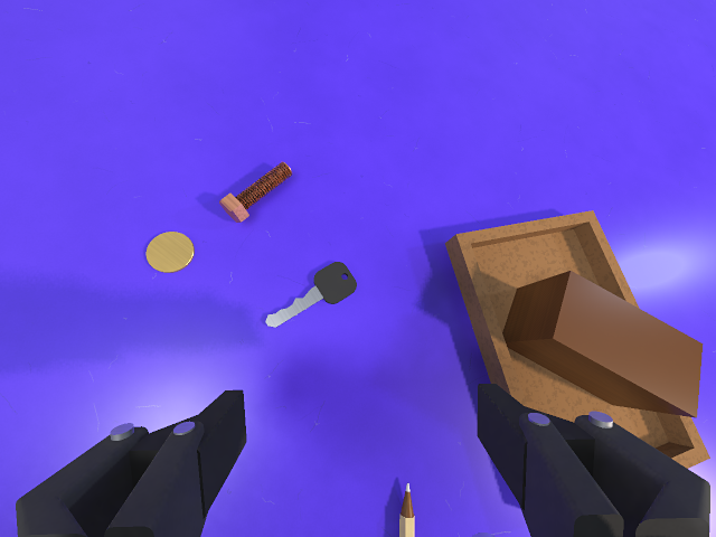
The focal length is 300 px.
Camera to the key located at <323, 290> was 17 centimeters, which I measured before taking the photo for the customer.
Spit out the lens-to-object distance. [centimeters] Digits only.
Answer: 17
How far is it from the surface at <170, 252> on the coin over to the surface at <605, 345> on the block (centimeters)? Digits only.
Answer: 22.7
